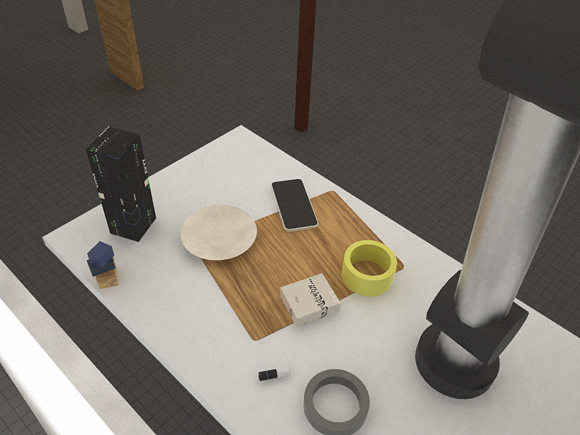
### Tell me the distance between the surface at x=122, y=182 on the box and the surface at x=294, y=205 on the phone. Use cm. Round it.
36

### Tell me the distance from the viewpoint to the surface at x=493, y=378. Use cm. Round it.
89

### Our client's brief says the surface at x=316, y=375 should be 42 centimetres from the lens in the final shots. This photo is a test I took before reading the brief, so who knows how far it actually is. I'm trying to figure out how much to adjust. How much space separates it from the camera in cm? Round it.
89

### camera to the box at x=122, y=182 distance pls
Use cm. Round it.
100

